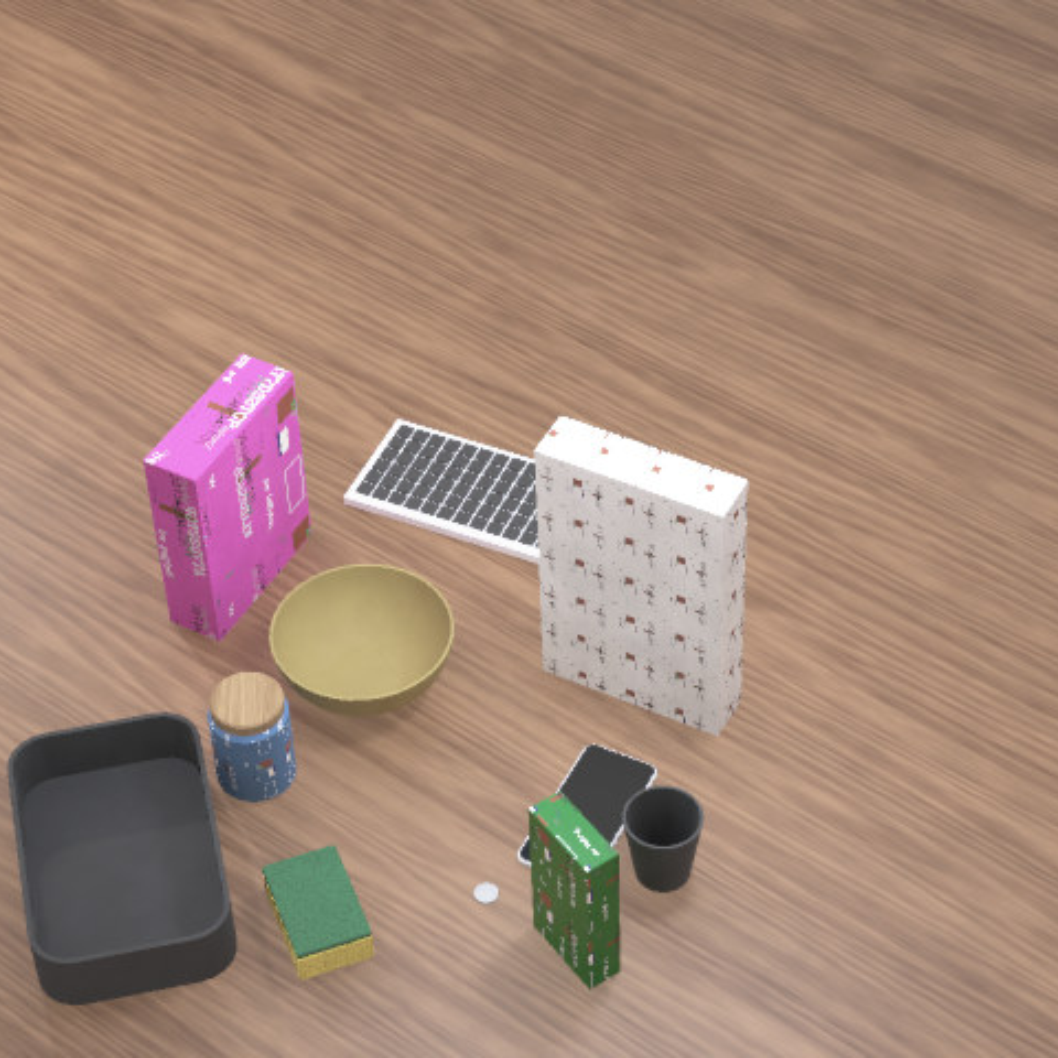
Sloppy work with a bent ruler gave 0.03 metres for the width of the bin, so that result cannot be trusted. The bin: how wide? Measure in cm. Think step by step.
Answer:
Depth ≈ 281.3 cm
Opposite edges: (21, 876), (218, 840)
Apparent size = √((218 - 21)² + (876 - 840)²) = 200 px
Focal length ≈ 2970 px
True size = depth × apparent size / focal length = 281.3 × 200 / 2970 = 18.9 cm
